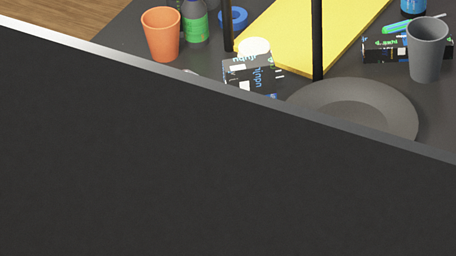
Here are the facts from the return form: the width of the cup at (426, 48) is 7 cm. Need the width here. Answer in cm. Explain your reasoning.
Physical size ~ 7.0 cm (given)
Answer: 7.0 cm
